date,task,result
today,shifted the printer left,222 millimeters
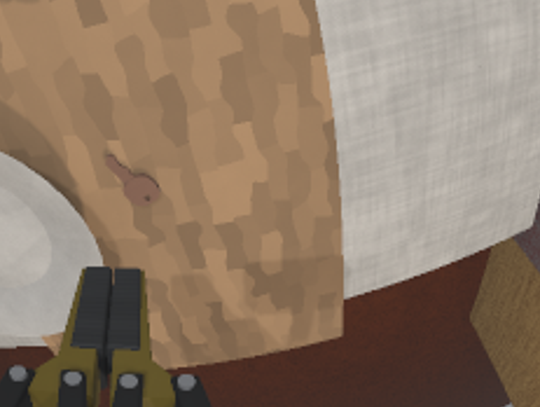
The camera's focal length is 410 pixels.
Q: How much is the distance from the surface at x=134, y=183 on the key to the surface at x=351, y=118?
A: 125 millimeters
